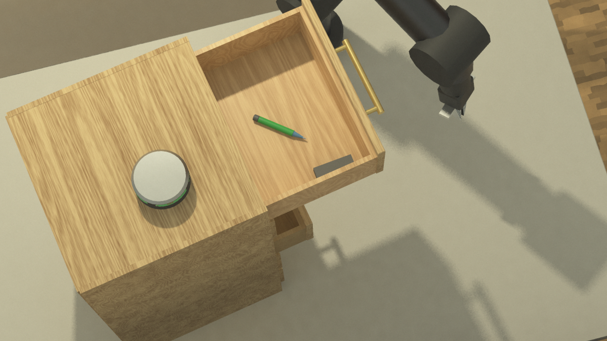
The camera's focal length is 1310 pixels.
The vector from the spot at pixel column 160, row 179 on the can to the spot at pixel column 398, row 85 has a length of 0.82m.
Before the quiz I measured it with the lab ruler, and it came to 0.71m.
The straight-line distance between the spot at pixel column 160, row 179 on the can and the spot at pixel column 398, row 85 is 0.71m.
